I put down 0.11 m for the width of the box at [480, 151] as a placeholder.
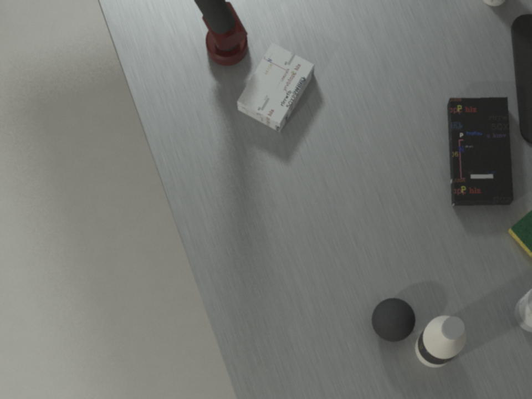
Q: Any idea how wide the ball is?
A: 0.07 m
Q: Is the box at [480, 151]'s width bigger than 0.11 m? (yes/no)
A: No
